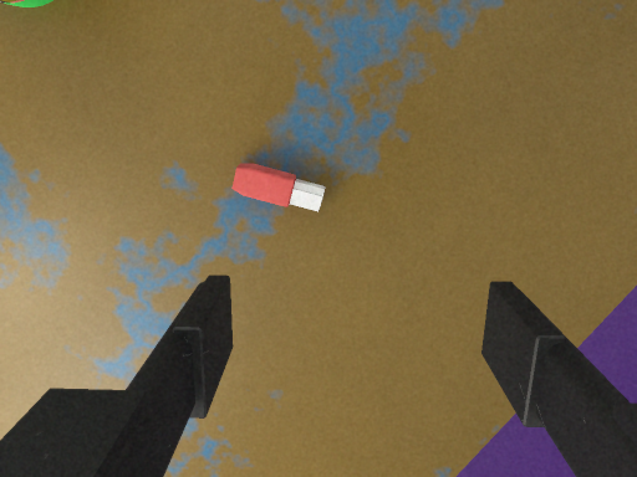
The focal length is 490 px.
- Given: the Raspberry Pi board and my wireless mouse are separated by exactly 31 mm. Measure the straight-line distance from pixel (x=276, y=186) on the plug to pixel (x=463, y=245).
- roughly 101 mm
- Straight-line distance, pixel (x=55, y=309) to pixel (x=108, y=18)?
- roughly 157 mm
